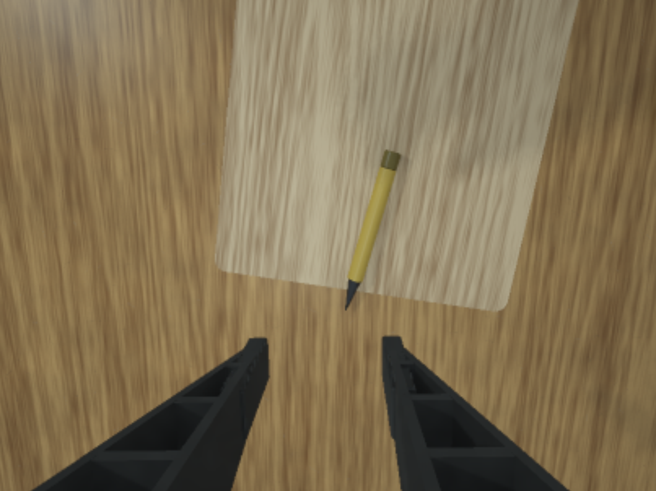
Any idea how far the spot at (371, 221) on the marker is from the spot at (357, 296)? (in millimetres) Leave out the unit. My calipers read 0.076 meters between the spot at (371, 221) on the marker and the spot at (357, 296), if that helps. 76
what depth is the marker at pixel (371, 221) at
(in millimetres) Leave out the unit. 348
